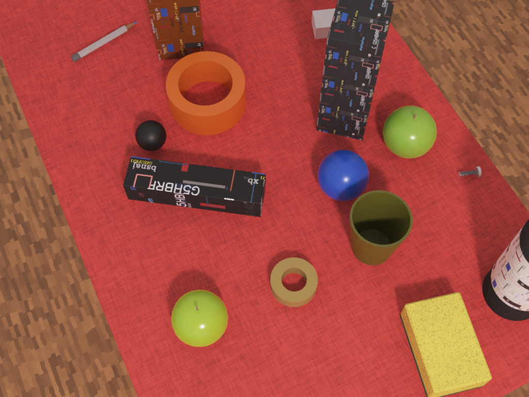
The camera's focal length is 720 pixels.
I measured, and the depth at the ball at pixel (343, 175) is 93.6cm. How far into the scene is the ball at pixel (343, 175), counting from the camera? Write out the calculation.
Depth = 93.6 cm (your figure)
No estimate is needed, so the answer is 93.6 cm.
